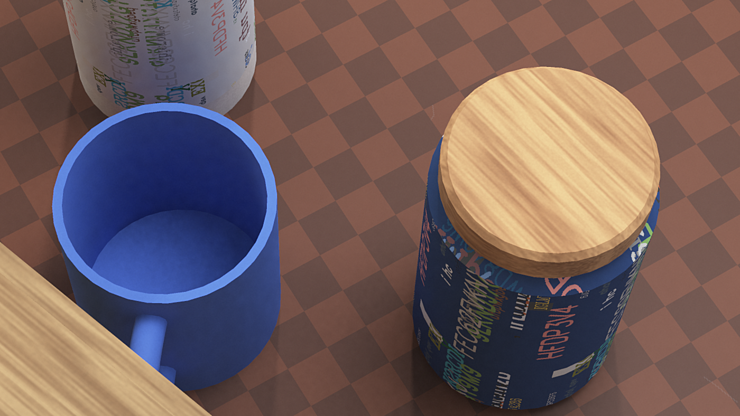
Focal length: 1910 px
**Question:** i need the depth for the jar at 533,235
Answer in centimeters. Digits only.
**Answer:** 54.5

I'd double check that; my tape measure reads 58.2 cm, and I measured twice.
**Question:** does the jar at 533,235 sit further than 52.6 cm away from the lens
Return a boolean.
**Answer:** true

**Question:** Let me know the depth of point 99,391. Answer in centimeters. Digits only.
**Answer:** 32.8

